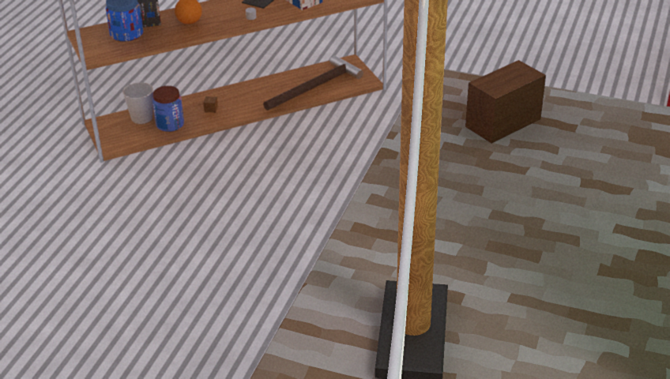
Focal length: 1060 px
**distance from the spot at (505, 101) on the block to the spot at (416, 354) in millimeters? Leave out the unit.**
338

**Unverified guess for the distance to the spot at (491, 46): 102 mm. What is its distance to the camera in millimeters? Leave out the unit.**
3082

